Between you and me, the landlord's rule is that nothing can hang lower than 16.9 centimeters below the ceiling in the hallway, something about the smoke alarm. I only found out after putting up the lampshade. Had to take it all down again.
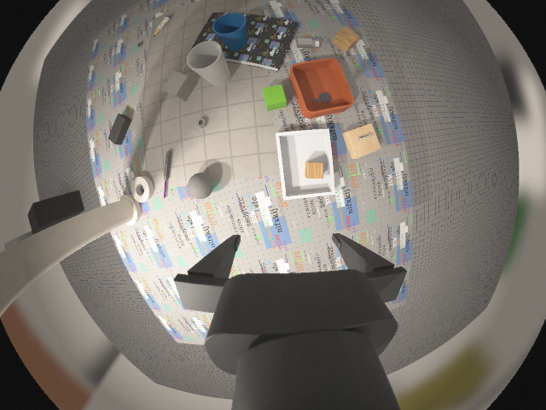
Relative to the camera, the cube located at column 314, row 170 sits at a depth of 35 centimeters.
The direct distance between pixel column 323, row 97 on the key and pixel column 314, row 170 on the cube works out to 16.7 centimeters.
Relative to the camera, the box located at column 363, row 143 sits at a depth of 34.2 centimeters.
